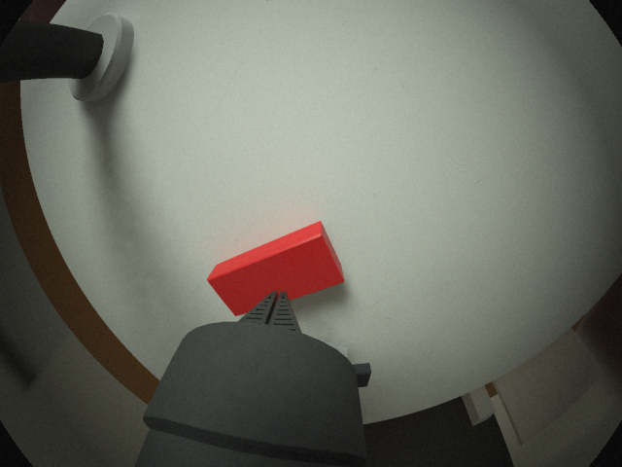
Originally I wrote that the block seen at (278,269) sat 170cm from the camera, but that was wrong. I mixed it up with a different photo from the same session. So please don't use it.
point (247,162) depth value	15.3cm.
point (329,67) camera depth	12.3cm.
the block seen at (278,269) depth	15.9cm.
